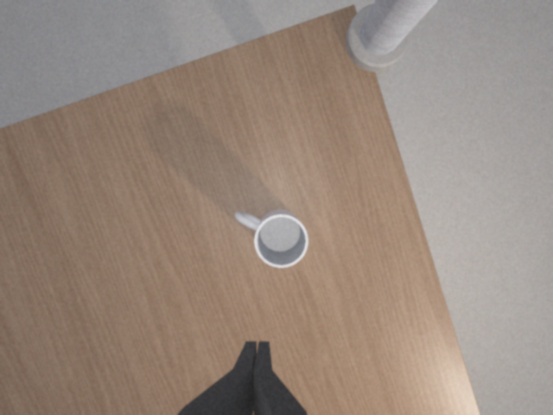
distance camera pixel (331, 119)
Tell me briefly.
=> 44.4cm, roughly.
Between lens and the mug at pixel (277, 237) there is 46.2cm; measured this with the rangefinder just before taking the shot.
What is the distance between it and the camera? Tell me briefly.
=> It's 46.2cm away.
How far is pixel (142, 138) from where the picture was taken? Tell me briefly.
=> The camera is 45.4cm from pixel (142, 138).
